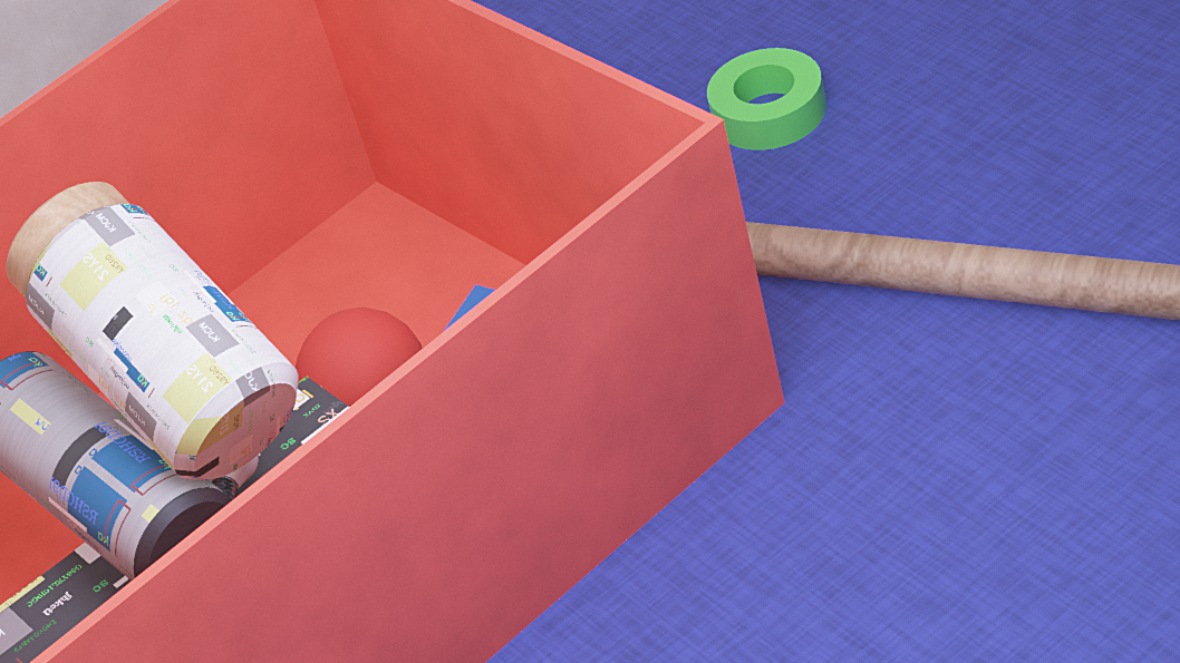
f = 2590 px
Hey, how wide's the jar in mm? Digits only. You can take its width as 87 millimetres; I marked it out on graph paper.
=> 87
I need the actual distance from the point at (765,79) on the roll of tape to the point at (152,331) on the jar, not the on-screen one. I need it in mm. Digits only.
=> 602
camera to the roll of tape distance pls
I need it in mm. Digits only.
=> 1846
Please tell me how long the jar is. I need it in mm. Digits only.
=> 186
